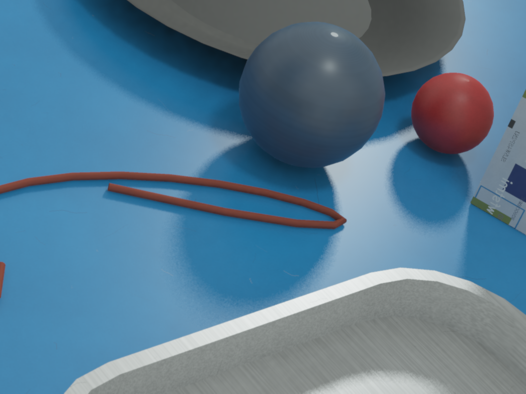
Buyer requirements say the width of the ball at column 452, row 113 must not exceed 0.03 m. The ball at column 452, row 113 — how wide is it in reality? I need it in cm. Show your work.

Depth ~ 70.8 cm
Edges: (423, 84), (481, 141)
Span in the image = sqrt((481 - 423)**2 + (141 - 84)**2) = 81 px
Focal length ~ 1470 px
Physical span = depth * span in the image / focal length = 70.8 * 81 / 1470 = 3.9 cm
